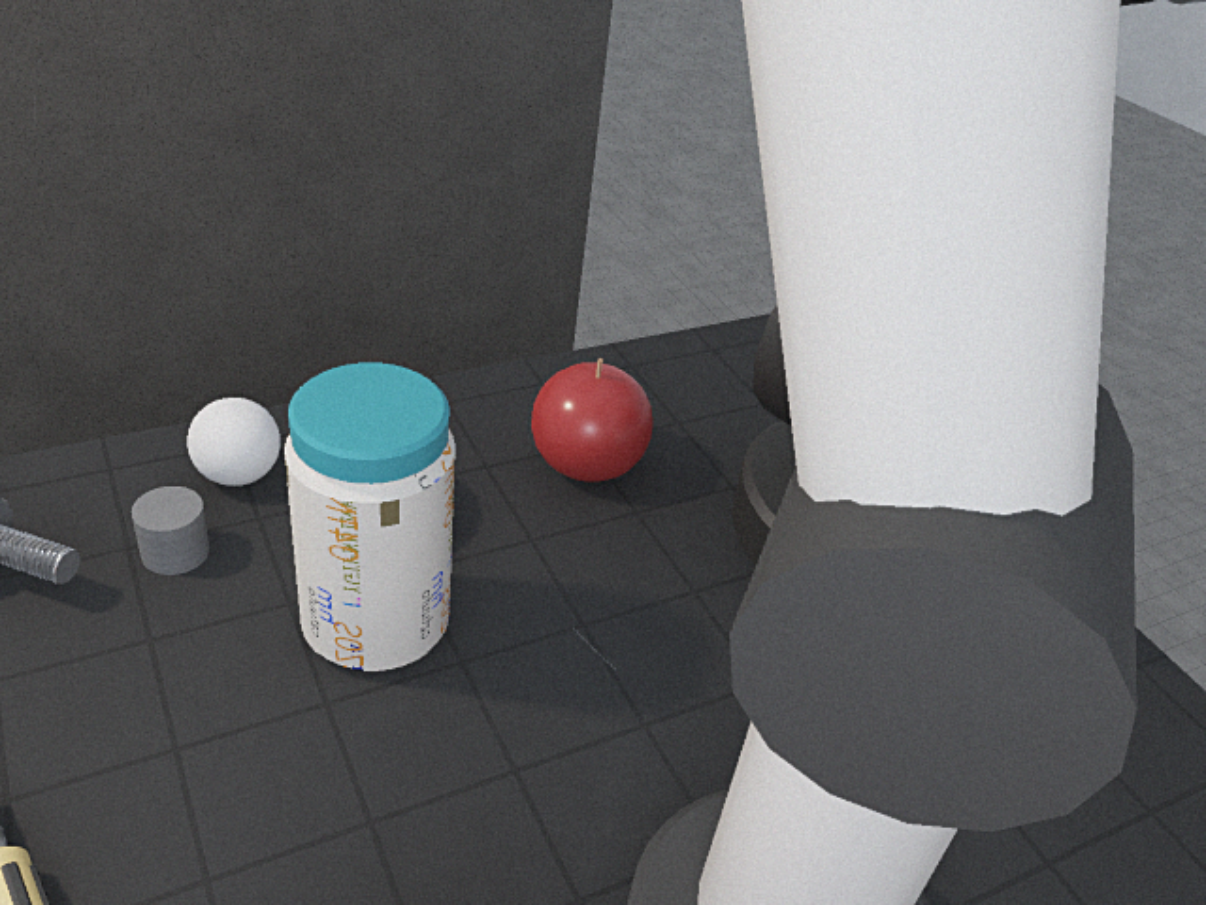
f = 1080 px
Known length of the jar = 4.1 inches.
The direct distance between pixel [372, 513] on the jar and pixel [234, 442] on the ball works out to 4.7 inches.
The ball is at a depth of 16.3 inches.
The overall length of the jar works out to 4.1 inches.
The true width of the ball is 1.3 inches.
